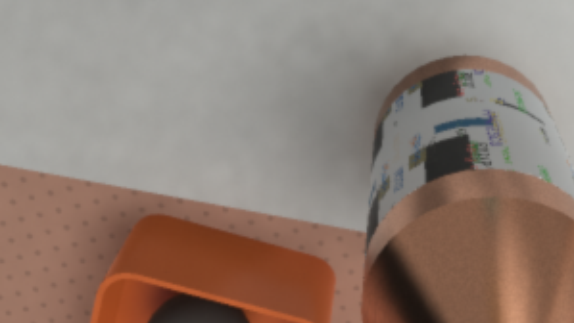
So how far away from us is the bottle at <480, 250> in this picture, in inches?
7.7

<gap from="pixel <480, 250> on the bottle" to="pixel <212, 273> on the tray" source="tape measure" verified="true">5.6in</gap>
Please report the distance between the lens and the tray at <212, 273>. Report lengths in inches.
12.5

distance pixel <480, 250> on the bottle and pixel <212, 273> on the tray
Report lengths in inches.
5.6

